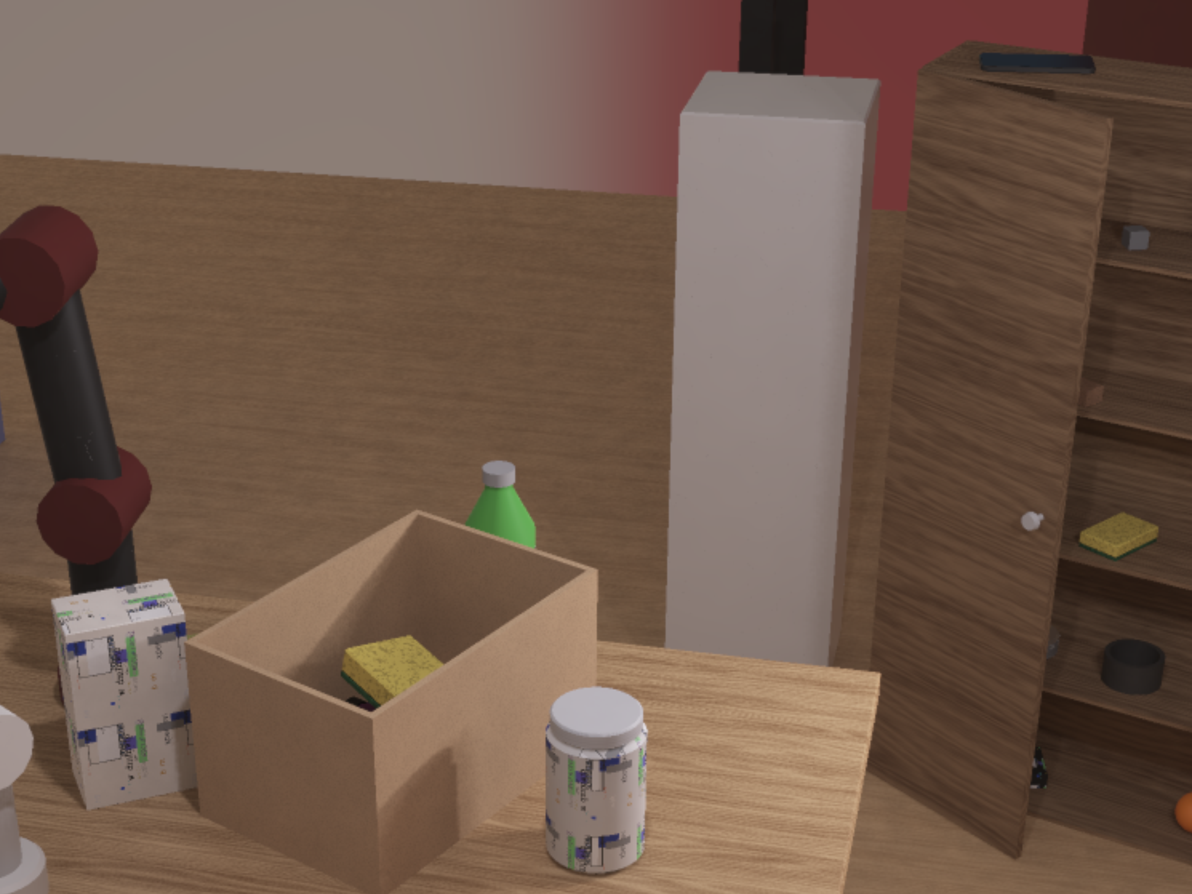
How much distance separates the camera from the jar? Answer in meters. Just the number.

1.68

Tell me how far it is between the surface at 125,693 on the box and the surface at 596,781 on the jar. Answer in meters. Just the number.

0.41

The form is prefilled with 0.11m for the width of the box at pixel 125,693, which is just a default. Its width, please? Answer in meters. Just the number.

0.1

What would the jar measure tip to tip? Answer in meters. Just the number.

0.15

